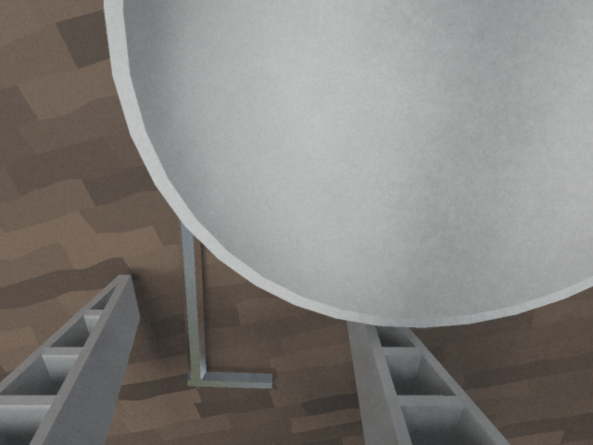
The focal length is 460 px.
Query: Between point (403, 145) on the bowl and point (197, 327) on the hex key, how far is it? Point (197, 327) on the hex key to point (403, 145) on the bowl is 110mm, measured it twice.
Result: 110mm.
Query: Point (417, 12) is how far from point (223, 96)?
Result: 59mm.
